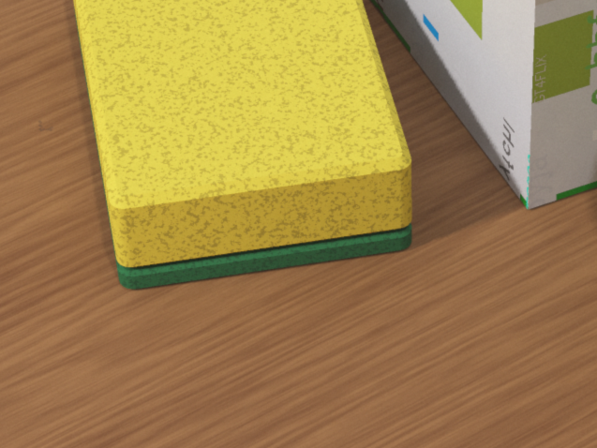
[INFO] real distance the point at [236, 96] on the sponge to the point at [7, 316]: 73 millimeters
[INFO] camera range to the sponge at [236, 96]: 567 millimeters
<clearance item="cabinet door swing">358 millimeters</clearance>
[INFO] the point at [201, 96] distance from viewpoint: 567 millimeters
